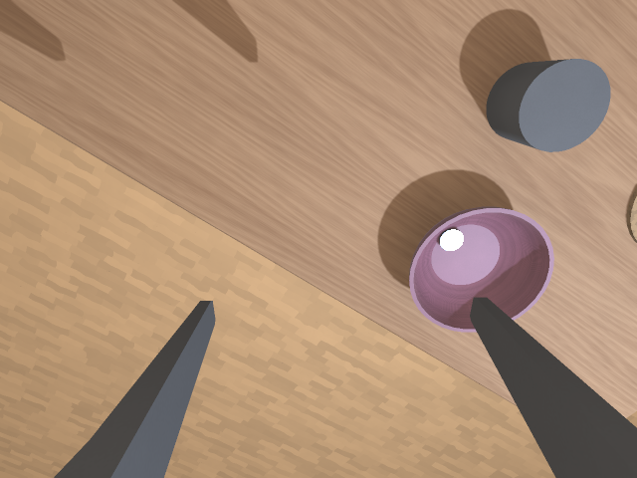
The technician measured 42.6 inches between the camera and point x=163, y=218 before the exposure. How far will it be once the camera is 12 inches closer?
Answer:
That would be 30.6 inches.
